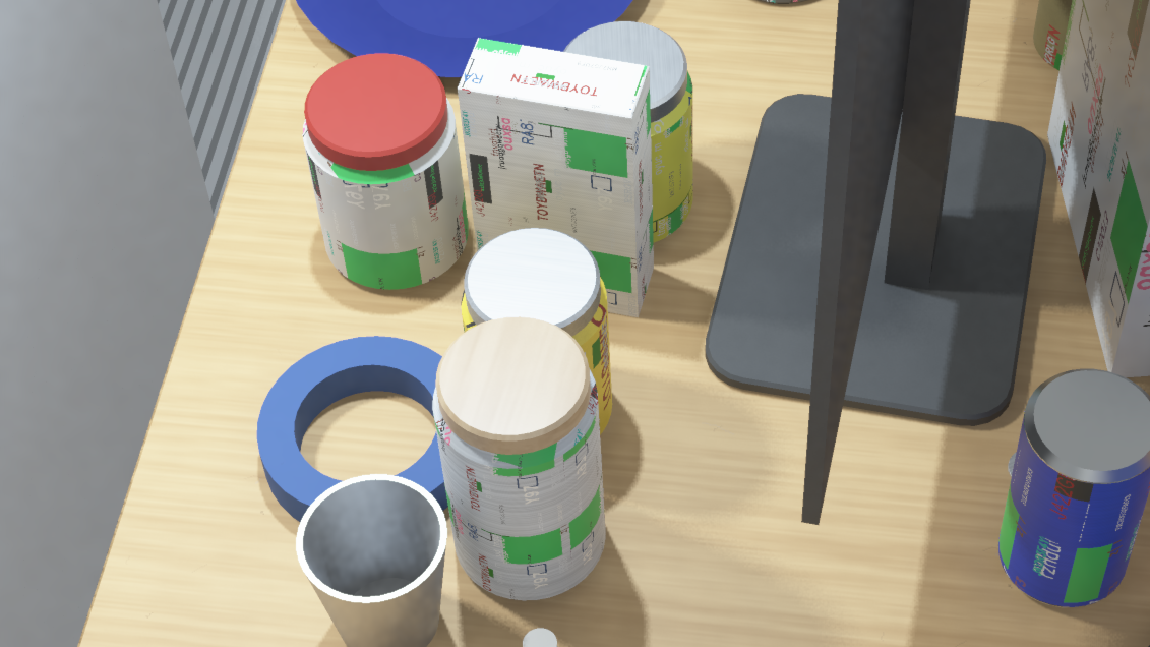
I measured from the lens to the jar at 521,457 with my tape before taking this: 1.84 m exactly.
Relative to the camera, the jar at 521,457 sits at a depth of 1.84 m.
